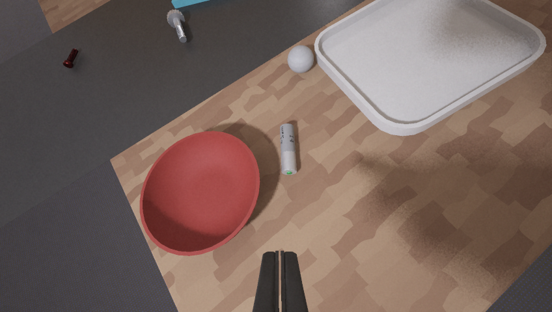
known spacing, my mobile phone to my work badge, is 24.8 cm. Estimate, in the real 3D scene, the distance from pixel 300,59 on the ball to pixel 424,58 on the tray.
approx 12.9 cm
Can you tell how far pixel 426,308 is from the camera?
I'd estimate 17.5 cm.
